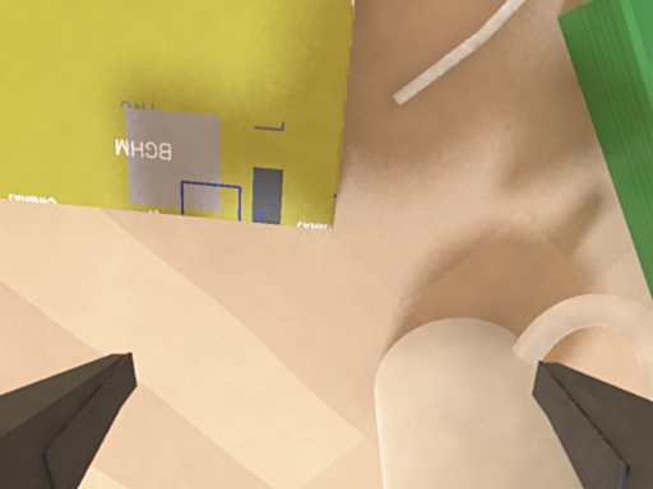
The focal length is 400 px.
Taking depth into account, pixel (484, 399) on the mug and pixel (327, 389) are 7.7 centimeters apart.
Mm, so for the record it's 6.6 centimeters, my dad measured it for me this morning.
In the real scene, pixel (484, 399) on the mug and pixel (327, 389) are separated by 6.6 centimeters, point to point.
